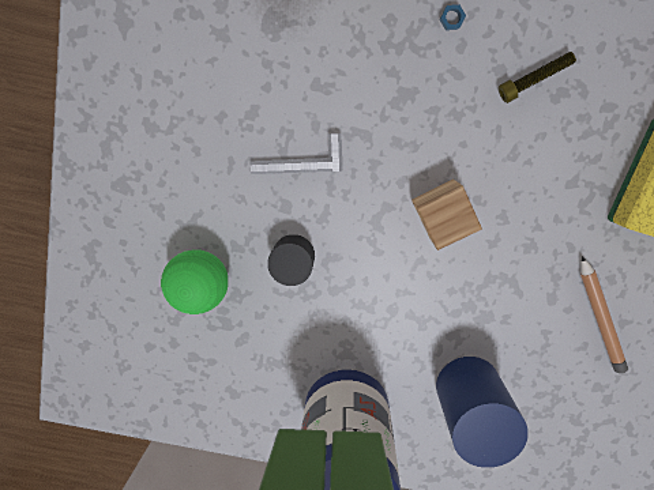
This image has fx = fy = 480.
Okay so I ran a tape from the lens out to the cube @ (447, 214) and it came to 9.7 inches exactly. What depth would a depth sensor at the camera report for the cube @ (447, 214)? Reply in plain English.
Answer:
Measured from the camera, the cube @ (447, 214) is 9.7 inches away.
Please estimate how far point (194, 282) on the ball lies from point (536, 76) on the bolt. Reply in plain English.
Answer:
A string stretched from point (194, 282) on the ball to point (536, 76) on the bolt would measure 8.2 inches.
